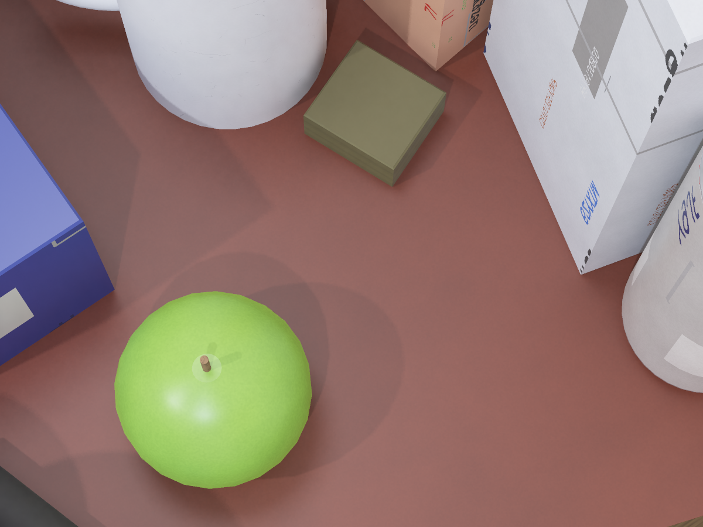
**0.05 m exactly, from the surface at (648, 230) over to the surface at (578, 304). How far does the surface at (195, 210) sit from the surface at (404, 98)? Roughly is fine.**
0.11 m.

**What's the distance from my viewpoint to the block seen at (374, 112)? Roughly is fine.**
0.75 m.

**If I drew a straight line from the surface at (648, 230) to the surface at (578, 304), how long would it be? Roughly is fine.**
0.05 m.

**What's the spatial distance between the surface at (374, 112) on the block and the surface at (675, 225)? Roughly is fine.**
0.18 m.

